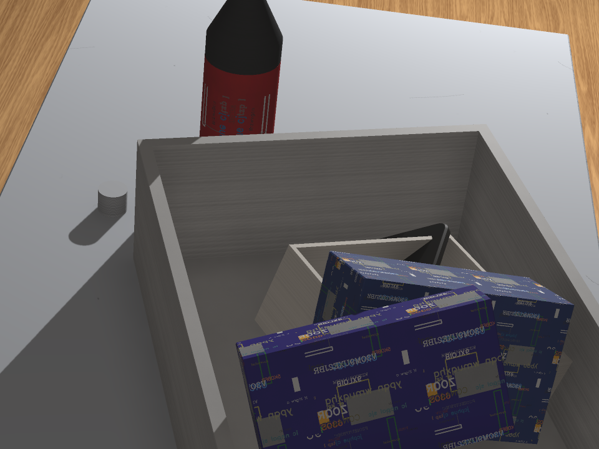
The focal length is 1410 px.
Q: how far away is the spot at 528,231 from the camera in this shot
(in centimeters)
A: about 110.6 cm
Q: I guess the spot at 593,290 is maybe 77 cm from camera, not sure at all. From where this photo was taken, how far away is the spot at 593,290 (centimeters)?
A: about 122.9 cm
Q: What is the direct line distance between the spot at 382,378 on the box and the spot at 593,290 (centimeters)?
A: about 40.8 cm
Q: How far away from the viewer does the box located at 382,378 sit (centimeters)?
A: about 87.9 cm
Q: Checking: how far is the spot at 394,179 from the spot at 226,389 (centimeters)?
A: about 24.9 cm
